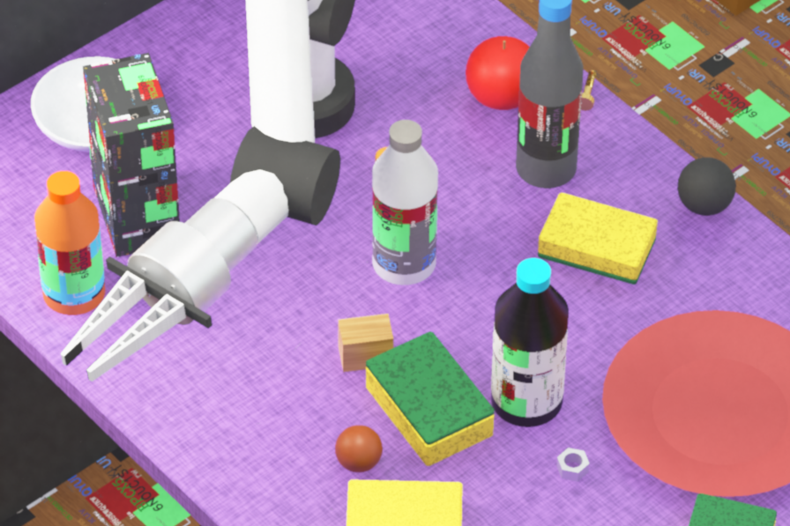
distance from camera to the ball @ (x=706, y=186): 3.3 metres
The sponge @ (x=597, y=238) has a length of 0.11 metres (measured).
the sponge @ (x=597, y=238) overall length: 0.11 metres
